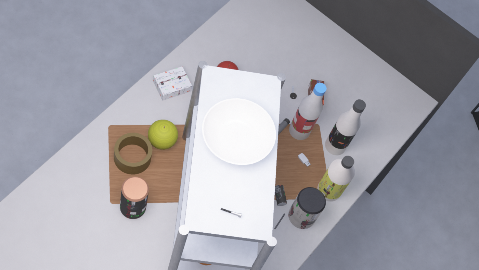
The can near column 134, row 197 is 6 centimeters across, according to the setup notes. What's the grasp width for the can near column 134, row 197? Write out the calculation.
Real size = 6.0 cm (your figure)
There's nothing to calculate: the width is 6.0 cm.
